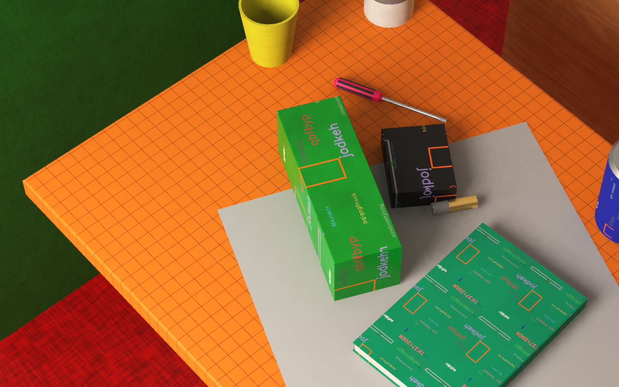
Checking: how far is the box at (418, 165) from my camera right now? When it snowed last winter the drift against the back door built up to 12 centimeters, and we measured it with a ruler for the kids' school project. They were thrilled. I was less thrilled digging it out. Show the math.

Actual span ~ 7.4 cm
Endpoints: (385, 170), (451, 159)
Span in pixels = sqrt((451 - 385)**2 + (170 - 159)**2) = 67 px
Focal length ~ 1550 px
Depth = focal length * actual span / span in pixels = 1550 * 7.4 / 67 = 171.2 cm
